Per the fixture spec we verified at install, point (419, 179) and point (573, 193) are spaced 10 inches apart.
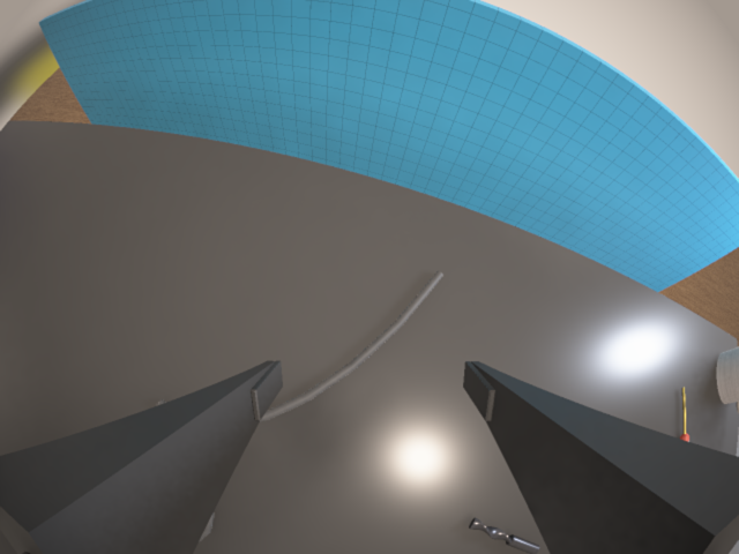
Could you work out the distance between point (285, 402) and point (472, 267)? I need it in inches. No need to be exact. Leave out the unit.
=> 7
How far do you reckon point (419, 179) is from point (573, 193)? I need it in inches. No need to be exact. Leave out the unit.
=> 10
